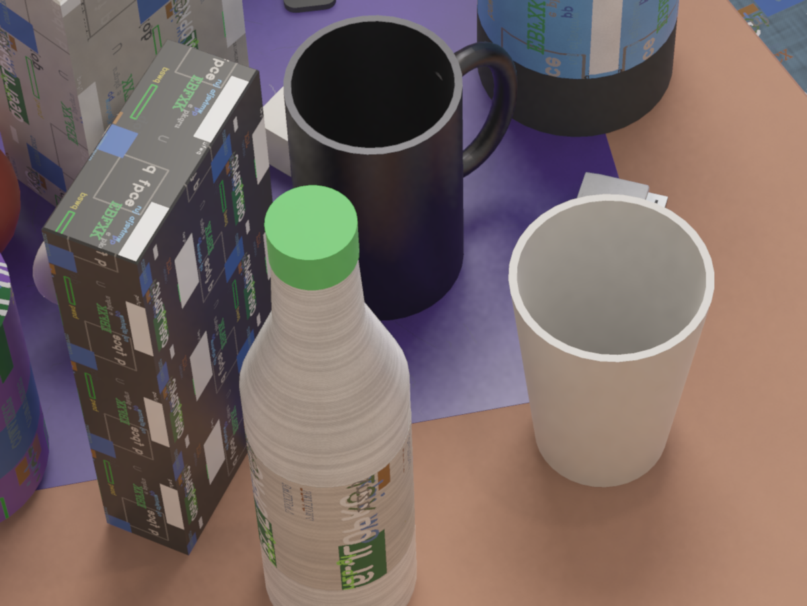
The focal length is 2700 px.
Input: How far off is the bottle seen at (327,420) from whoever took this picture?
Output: 924 mm
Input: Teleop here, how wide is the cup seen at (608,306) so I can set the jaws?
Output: 72 mm
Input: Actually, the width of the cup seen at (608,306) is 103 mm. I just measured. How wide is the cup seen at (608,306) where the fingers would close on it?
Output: 103 mm
